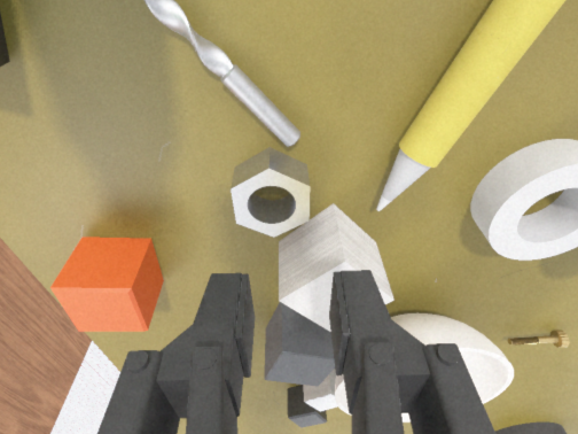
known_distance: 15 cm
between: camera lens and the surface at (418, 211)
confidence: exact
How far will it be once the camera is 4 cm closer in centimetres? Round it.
11 cm
